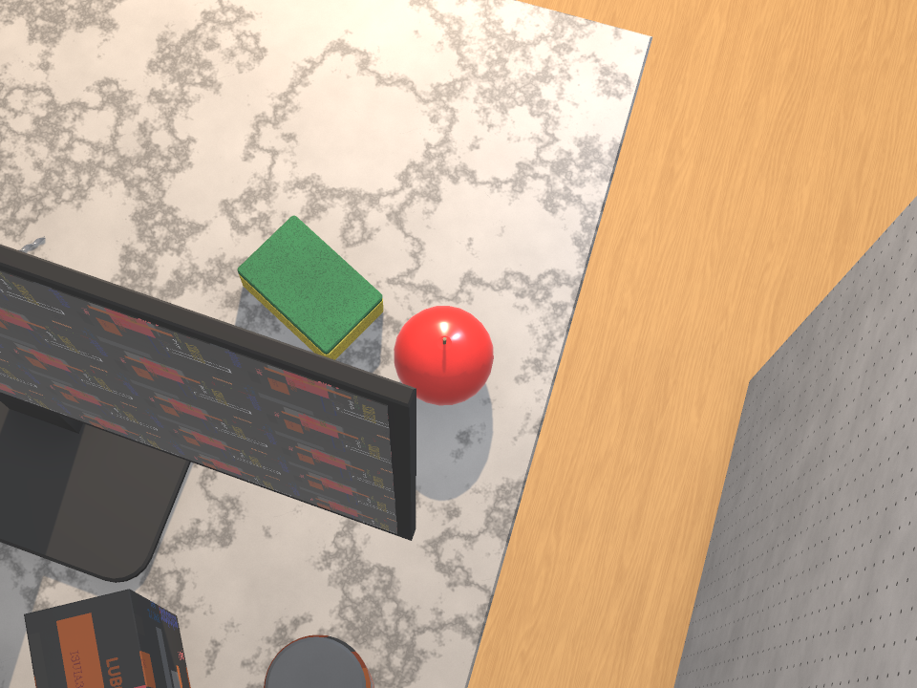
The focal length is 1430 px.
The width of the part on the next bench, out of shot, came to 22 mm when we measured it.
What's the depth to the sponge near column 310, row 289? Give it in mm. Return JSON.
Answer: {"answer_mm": 1033}
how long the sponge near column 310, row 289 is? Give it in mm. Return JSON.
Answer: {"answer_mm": 97}
